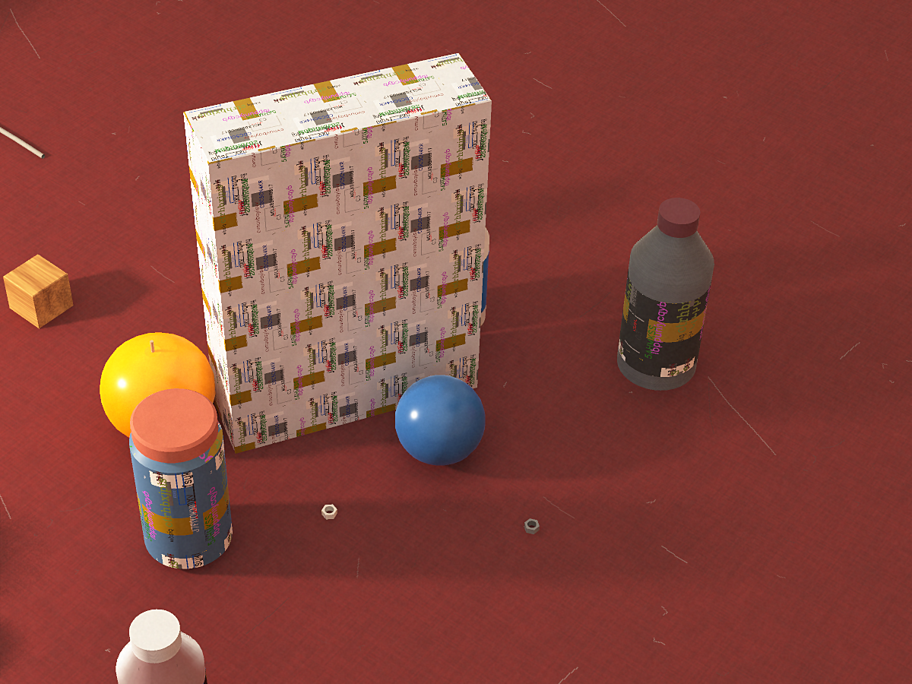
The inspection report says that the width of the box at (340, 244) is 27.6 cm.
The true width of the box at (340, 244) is 27.6 cm.
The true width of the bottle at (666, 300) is 8.4 cm.
